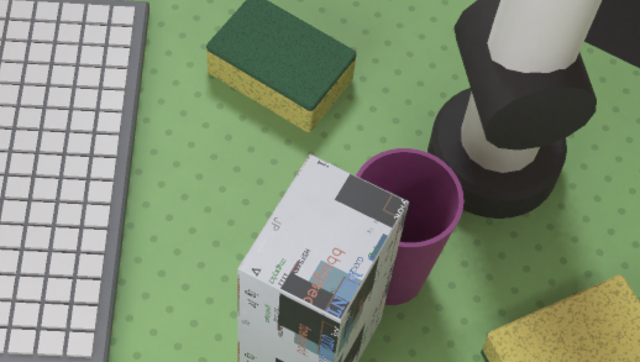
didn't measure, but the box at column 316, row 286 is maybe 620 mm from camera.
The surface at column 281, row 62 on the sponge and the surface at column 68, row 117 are 158 mm apart.
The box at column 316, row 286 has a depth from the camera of 705 mm.
